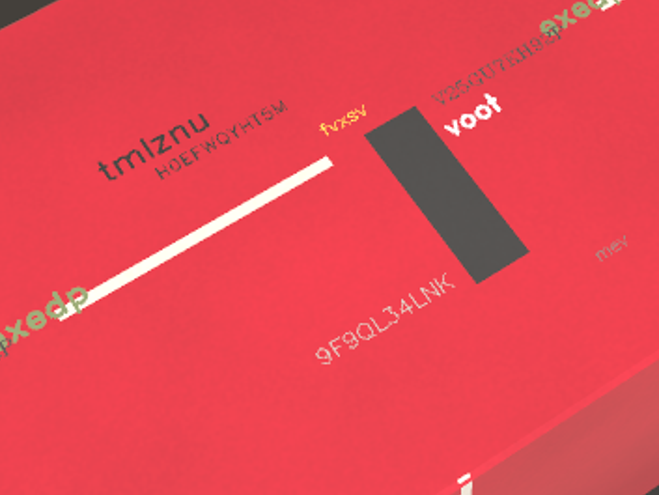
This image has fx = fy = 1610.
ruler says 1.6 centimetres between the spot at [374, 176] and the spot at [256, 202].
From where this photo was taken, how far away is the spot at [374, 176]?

about 21.4 centimetres

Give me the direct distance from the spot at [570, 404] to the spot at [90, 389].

about 6 centimetres

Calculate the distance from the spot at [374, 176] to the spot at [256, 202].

1.6 centimetres

